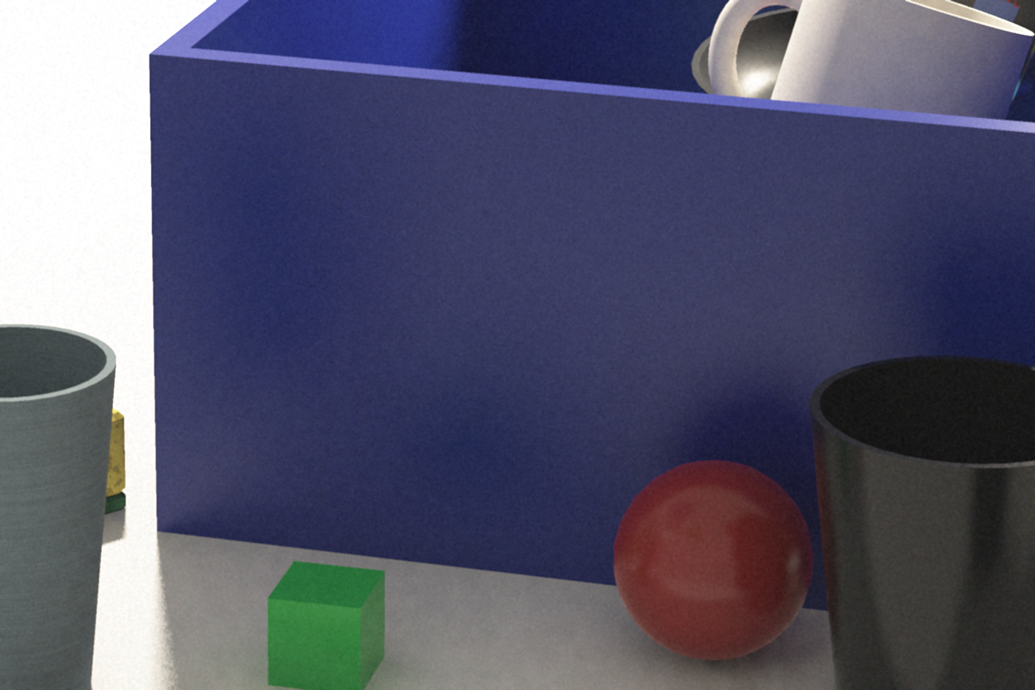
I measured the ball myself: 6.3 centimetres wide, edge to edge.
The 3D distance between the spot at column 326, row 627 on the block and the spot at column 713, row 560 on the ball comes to 12.3 centimetres.
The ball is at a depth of 118 centimetres.
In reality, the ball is 6.3 centimetres wide.
